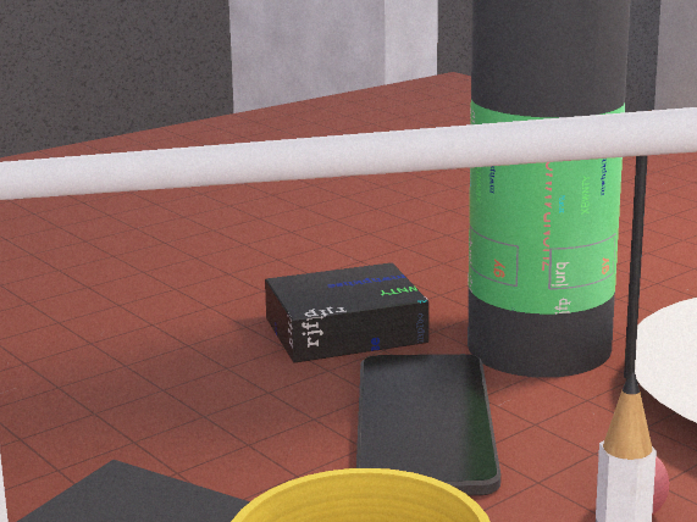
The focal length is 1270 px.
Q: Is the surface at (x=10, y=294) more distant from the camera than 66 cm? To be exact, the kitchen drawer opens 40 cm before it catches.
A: yes
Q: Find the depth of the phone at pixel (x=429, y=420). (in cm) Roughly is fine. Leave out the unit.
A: 67
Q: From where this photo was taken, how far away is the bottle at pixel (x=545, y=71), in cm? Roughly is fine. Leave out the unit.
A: 67
